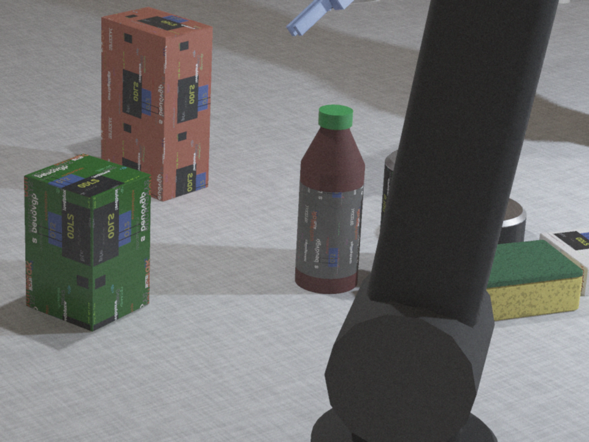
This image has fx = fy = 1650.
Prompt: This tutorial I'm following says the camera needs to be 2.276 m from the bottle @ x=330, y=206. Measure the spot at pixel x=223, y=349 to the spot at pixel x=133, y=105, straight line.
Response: About 0.377 m.

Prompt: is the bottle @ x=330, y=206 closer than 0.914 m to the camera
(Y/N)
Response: N.

